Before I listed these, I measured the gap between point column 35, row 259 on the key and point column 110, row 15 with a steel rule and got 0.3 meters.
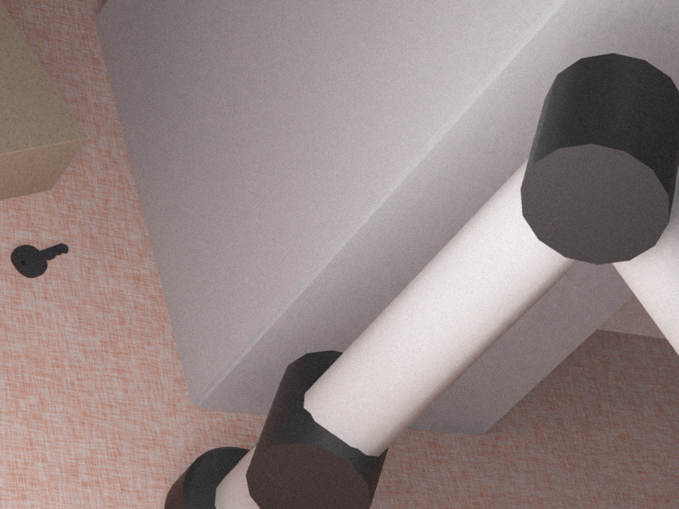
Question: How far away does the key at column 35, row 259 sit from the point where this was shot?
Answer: Approx. 1.7 meters

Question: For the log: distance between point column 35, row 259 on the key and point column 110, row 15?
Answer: 0.3 meters

